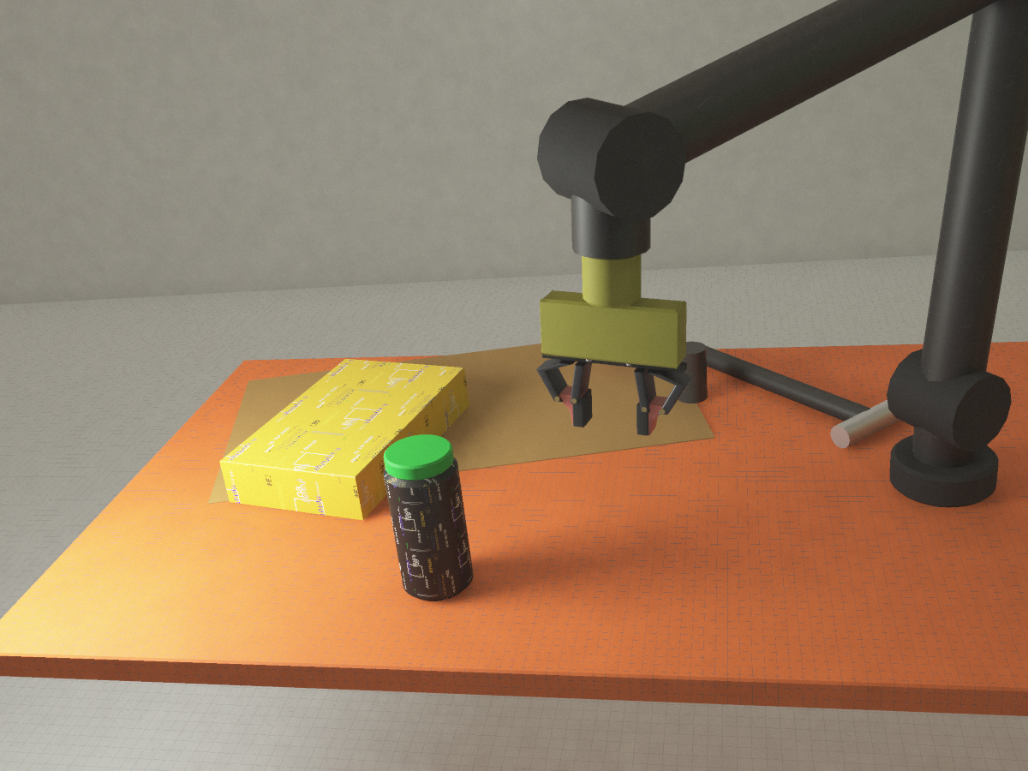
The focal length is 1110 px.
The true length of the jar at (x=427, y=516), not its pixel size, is 6.2 inches.
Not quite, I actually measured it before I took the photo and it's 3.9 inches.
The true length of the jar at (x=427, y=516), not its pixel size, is 3.9 inches.
